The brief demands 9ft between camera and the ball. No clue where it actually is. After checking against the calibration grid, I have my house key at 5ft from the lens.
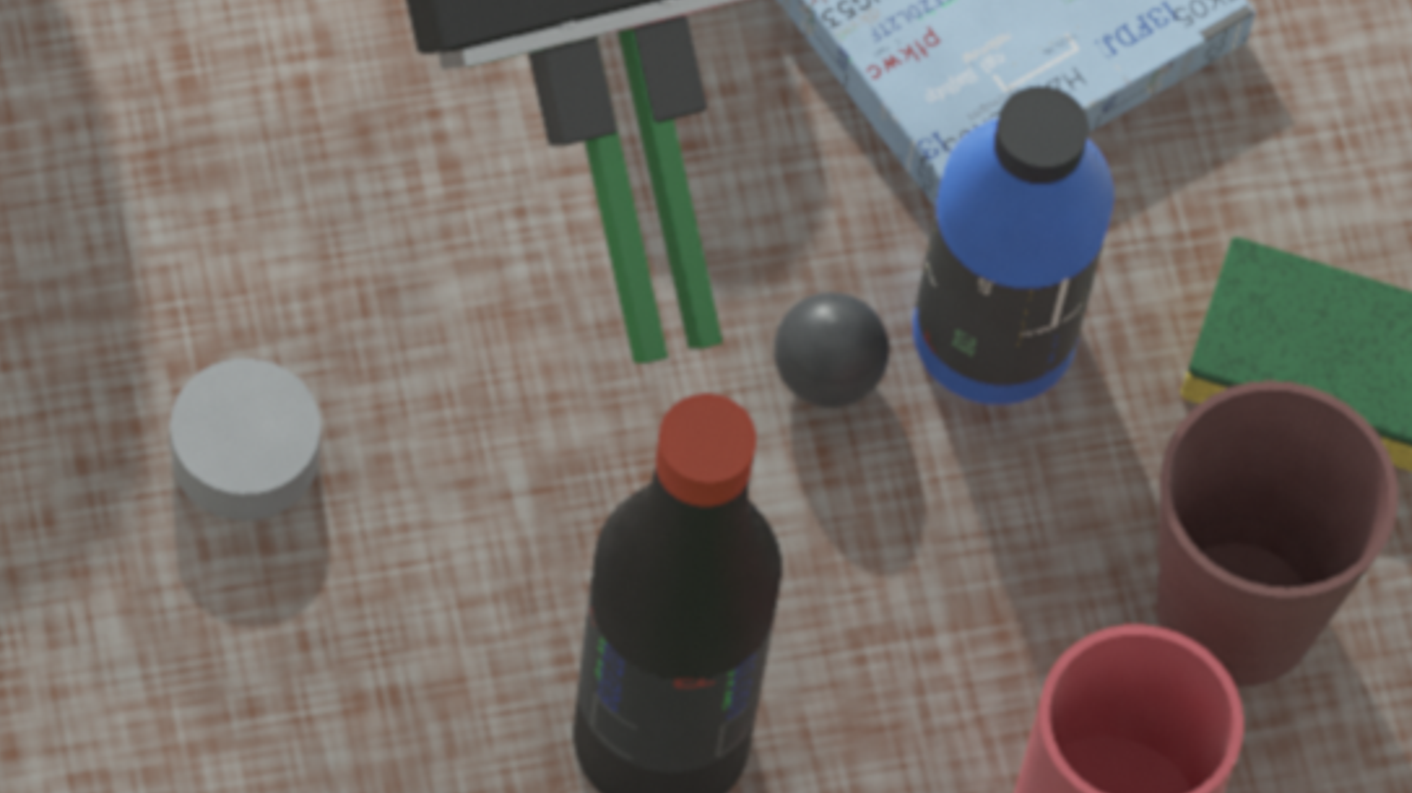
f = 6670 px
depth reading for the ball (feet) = 7.4
